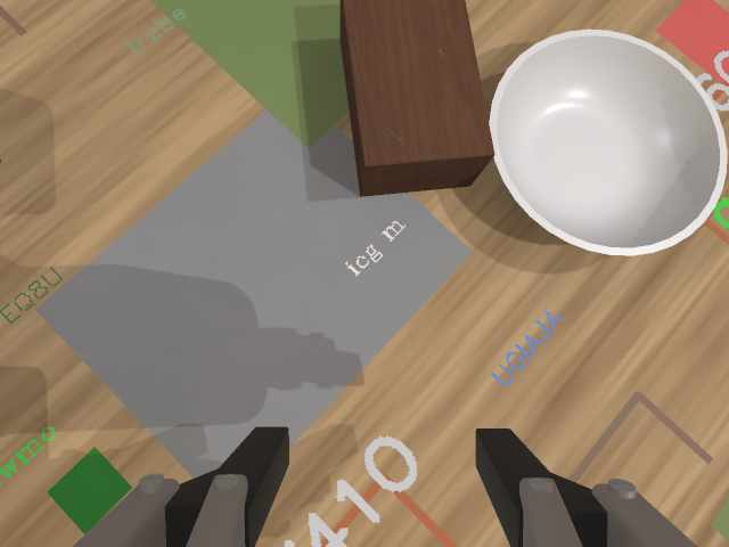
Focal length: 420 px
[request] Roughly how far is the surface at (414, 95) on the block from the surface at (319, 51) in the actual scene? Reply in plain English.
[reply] A straight line from the surface at (414, 95) on the block to the surface at (319, 51) would be 63 mm long.
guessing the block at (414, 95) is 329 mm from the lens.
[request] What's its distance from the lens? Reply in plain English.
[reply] The z-distance from the camera to the block at (414, 95) is 157 mm.
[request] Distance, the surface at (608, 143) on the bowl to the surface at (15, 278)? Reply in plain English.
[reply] In the real scene, the surface at (608, 143) on the bowl and the surface at (15, 278) are separated by 253 mm, point to point.
